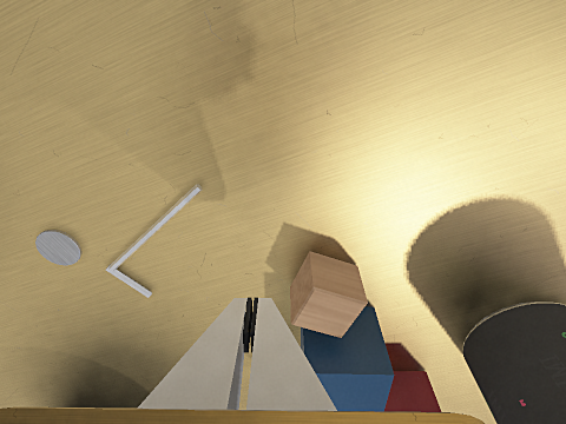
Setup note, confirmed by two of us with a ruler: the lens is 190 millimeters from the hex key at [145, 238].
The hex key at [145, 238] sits 190 millimeters from the camera.
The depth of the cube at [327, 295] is 176 millimeters.
